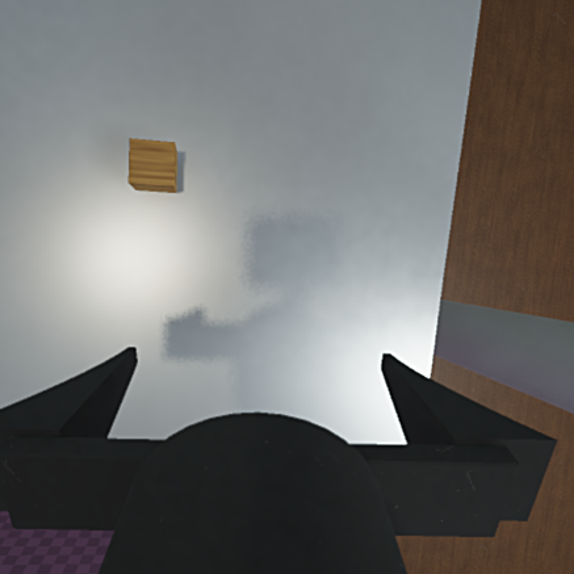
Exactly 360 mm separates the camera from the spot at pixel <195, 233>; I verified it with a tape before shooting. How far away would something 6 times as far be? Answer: 2160 mm
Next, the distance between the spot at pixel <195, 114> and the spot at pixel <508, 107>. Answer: 1567 mm
